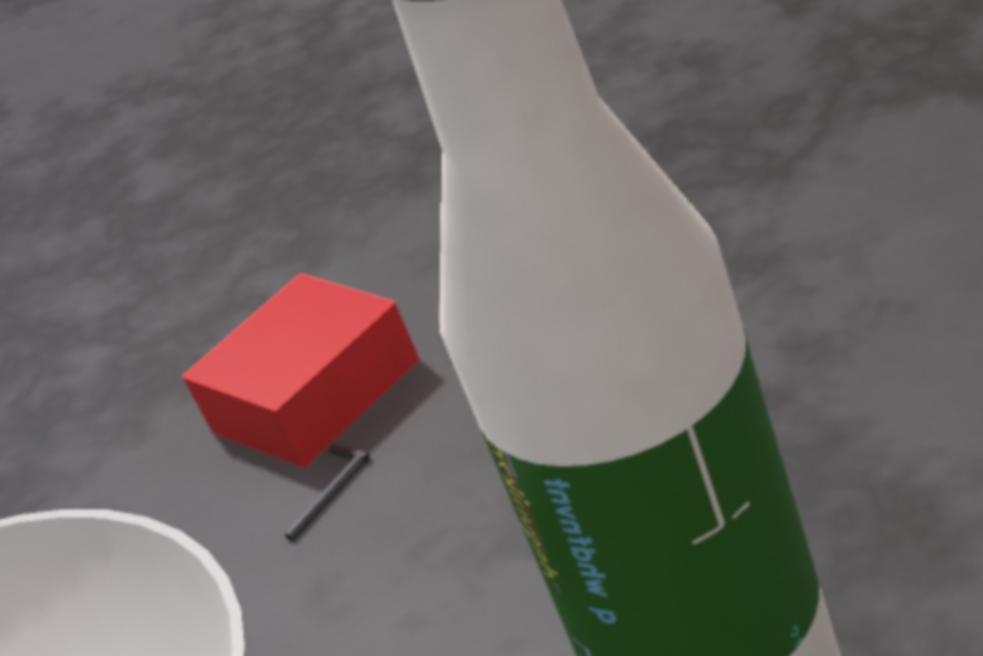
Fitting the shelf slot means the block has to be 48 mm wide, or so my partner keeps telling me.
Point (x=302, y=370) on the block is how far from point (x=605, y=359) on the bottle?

Approx. 252 mm.

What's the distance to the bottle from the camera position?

Approx. 395 mm.

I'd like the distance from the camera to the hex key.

Approx. 613 mm.

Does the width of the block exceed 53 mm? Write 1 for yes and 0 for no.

1

